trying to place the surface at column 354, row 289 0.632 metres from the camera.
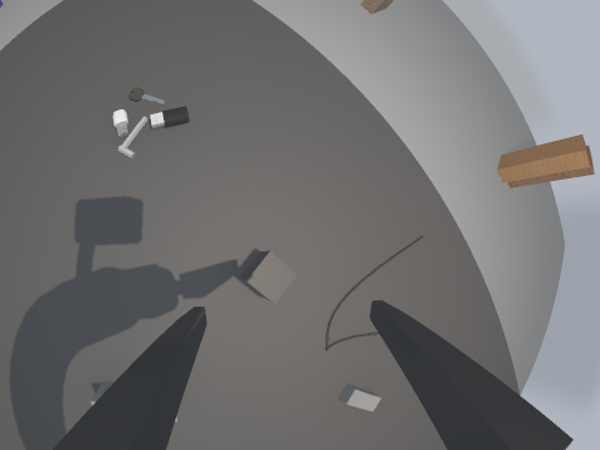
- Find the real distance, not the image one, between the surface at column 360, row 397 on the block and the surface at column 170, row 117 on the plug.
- A string stretched from the surface at column 360, row 397 on the block to the surface at column 170, row 117 on the plug would measure 0.421 metres.
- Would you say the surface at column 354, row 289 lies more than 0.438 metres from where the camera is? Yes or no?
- no
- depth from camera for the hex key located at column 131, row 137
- The range from the camera to the hex key located at column 131, row 137 is 0.239 metres.
